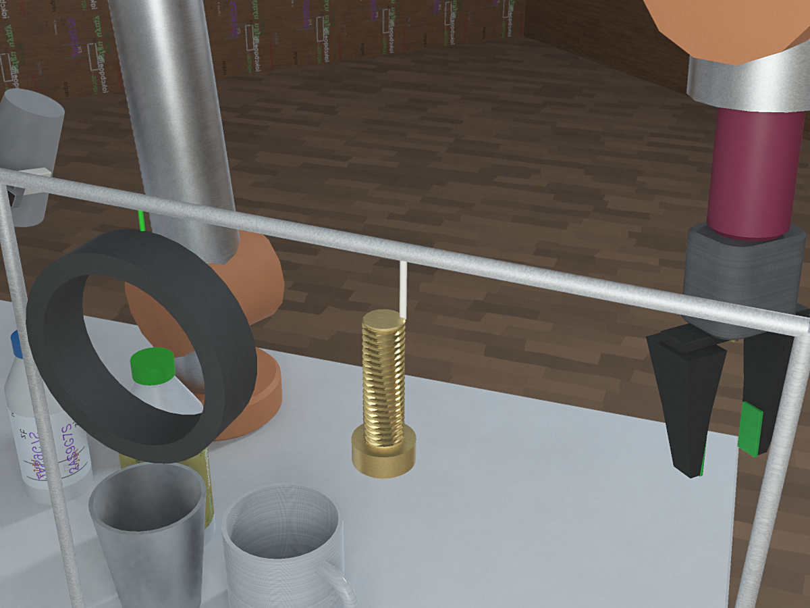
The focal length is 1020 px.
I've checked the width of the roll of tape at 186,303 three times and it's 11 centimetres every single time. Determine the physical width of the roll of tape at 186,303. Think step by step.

Real size ~ 11.0 cm (as stated)
So the width is 11.0 cm.
